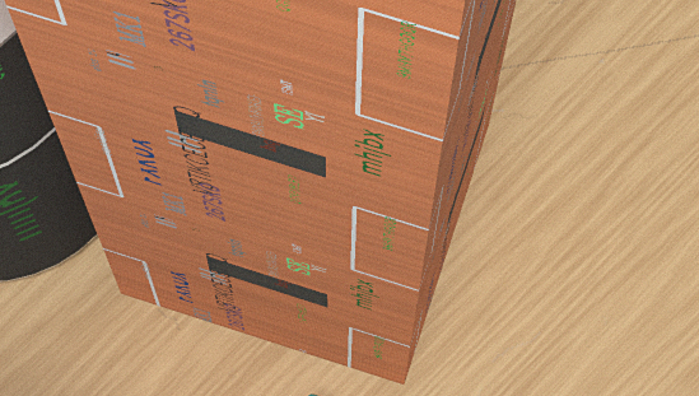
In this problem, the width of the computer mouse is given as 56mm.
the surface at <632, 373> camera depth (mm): 416
